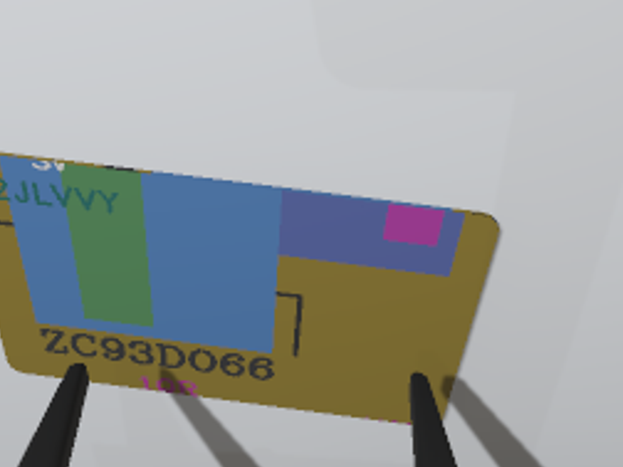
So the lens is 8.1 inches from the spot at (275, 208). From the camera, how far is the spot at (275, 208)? Seen from the camera, the spot at (275, 208) lies at a depth of 8.1 inches.
